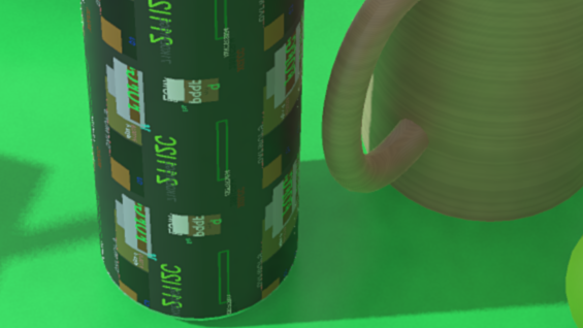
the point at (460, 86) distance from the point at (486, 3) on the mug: 1.3 inches.
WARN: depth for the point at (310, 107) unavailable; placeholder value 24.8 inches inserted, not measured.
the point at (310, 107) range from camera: 26 inches.
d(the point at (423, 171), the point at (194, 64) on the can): 4.6 inches.
